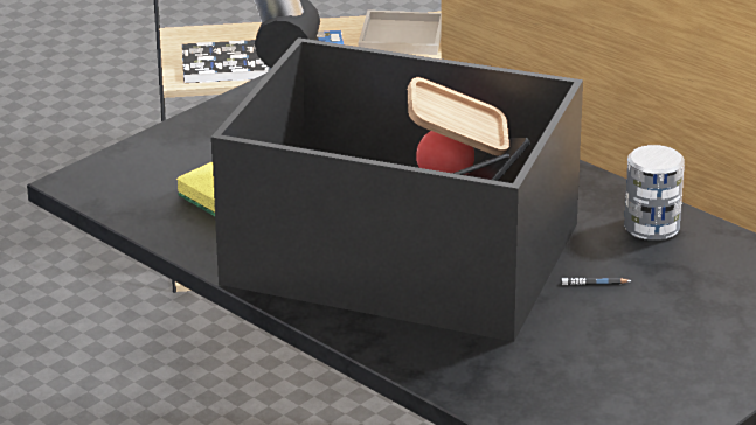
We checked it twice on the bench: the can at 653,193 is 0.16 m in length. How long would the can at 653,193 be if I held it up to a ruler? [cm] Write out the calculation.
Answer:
True size ≈ 16.0 cm (as stated)
No estimate is needed, so the answer is 16.0 cm.
